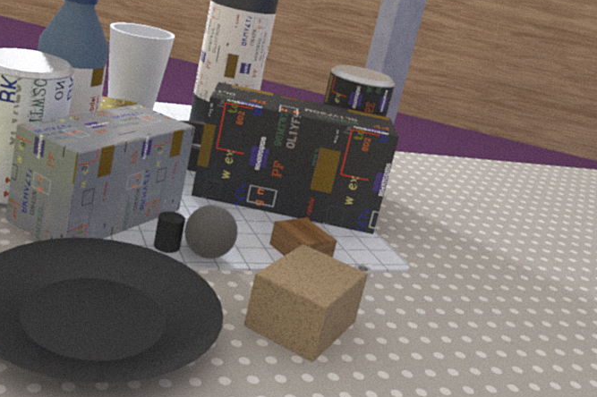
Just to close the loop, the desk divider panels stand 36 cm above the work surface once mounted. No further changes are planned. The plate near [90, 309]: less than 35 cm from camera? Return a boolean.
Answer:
False
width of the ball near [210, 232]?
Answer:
3.9 cm.
